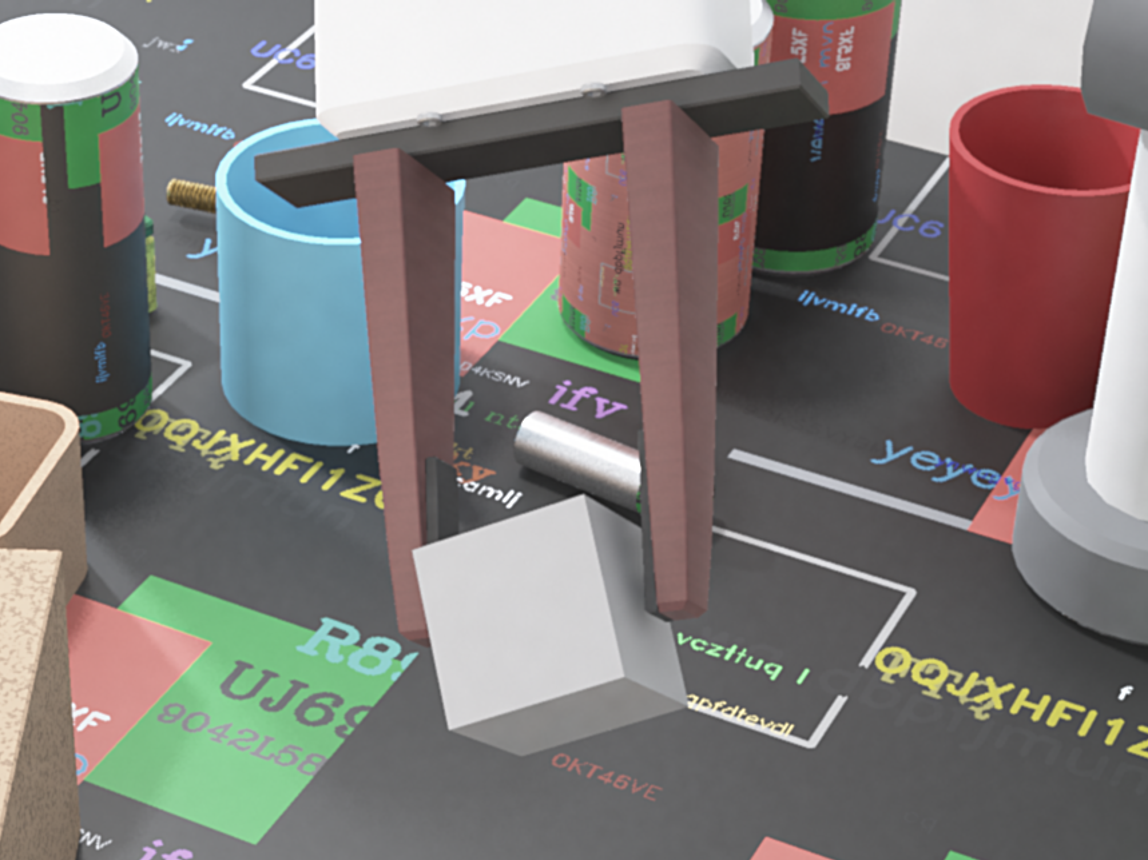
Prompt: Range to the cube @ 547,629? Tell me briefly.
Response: I'd estimate 56.9 centimeters.

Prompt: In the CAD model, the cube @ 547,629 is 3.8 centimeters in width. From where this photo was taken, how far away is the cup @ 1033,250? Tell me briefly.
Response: That's 94 centimeters.

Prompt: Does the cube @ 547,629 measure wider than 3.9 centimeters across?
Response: No

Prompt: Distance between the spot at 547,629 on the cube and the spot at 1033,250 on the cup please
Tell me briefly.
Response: It comes to 44.4 centimeters.

